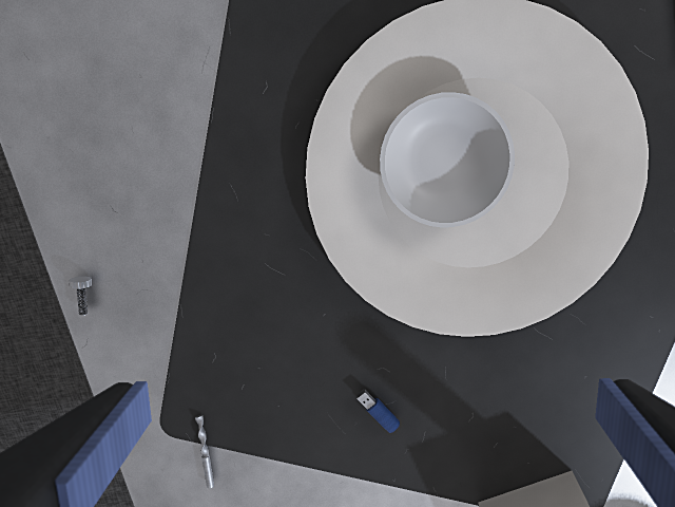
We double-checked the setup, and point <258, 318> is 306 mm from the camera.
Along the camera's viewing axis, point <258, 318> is 306 mm out.
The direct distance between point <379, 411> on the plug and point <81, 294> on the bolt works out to 163 mm.
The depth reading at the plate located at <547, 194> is 274 mm.
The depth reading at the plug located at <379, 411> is 307 mm.
